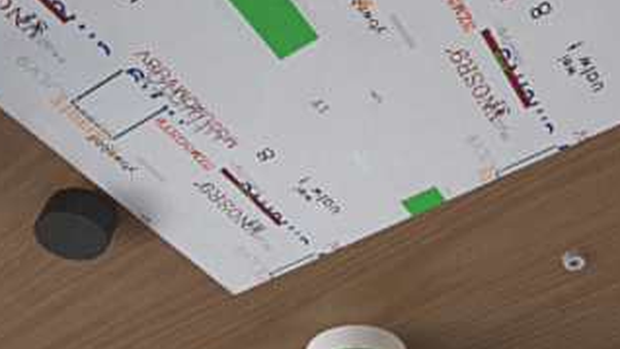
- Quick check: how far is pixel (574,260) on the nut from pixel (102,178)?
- About 23.9 centimeters
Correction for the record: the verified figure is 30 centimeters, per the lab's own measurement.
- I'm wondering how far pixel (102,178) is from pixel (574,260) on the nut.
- 30 centimeters
